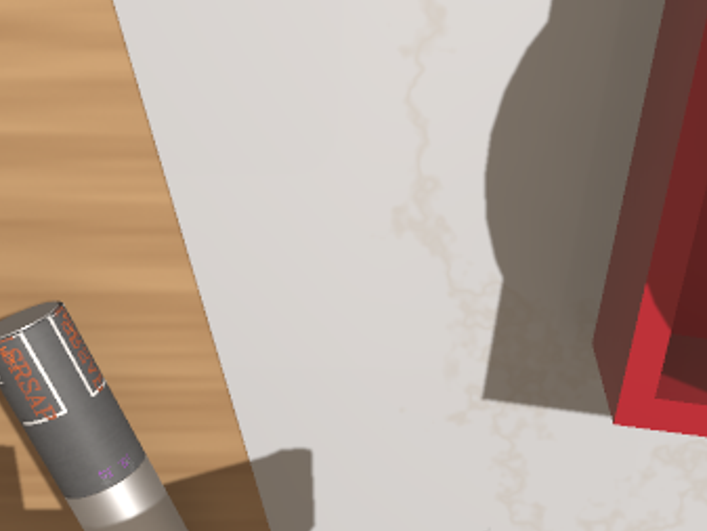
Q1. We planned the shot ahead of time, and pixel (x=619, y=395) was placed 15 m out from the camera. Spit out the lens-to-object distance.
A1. About 14.6 centimeters, going by the photo. Is 15 m a typo?

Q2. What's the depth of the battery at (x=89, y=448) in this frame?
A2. ~17.5 centimeters

